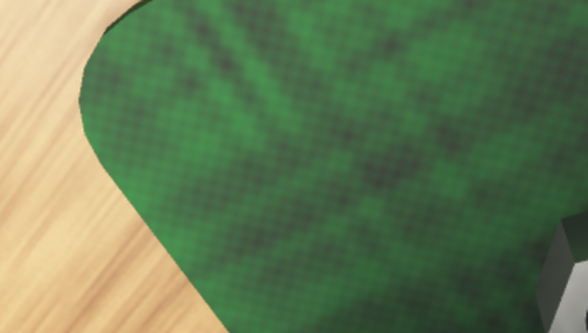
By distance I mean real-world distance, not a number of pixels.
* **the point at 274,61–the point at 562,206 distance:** 0.034 m
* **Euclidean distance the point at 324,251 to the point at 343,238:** 0.003 m
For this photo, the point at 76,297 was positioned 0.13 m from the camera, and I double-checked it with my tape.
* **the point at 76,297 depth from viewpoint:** 0.13 m
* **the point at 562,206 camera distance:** 0.118 m
